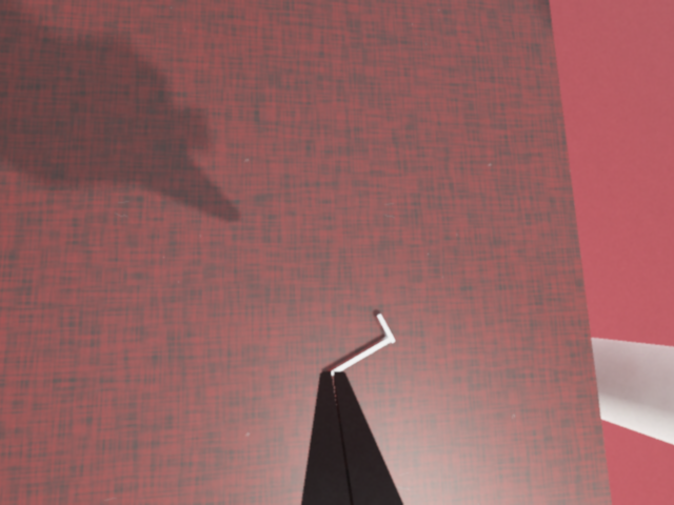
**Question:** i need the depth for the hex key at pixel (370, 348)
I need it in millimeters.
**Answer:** 265 millimeters

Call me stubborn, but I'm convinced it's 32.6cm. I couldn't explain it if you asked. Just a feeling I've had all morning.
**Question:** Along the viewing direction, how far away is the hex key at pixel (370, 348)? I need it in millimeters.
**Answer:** 265 millimeters

